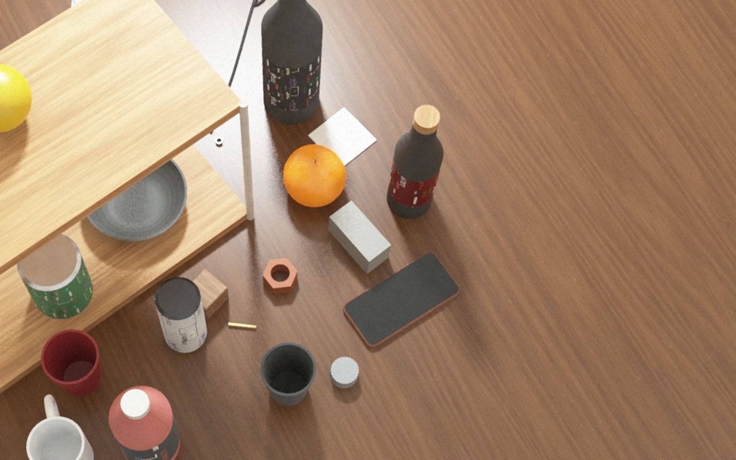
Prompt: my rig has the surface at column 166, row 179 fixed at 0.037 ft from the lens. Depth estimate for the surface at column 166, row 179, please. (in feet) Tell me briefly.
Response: I think there's been a mix-up: it looks like 5.4 ft, not 0.037 ft.

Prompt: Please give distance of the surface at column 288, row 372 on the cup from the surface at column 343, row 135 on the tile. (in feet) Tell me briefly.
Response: That's roughly 1.1 ft.

